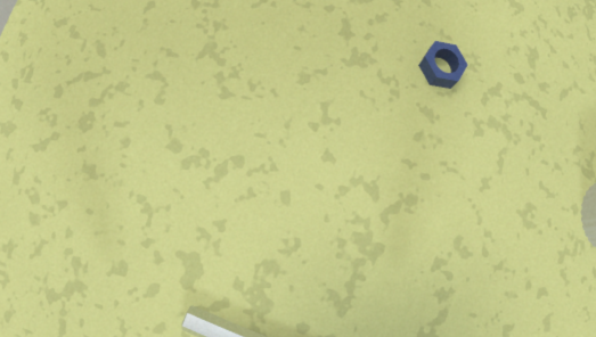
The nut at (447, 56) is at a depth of 16 cm.
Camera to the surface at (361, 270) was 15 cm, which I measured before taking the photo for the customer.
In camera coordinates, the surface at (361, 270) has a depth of 15 cm.
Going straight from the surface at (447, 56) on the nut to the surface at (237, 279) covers 12 cm.
